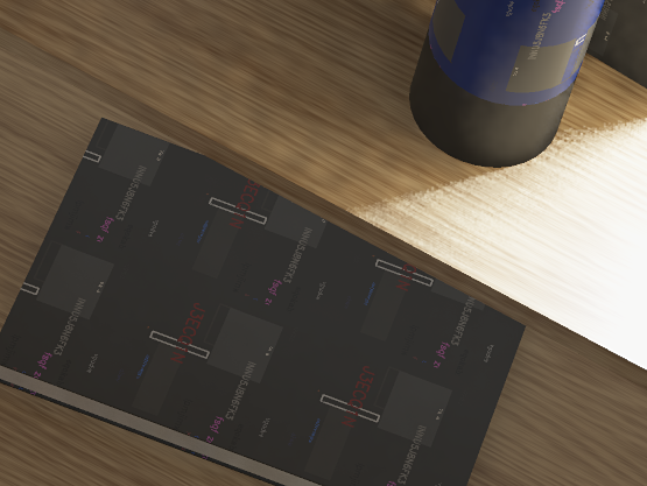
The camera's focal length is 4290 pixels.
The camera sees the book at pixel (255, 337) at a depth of 6.4 ft.
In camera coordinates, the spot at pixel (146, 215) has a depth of 6.5 ft.
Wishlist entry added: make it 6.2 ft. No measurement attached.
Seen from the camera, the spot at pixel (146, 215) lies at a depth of 6.5 ft.
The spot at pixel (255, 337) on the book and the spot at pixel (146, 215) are 0.3 ft apart.
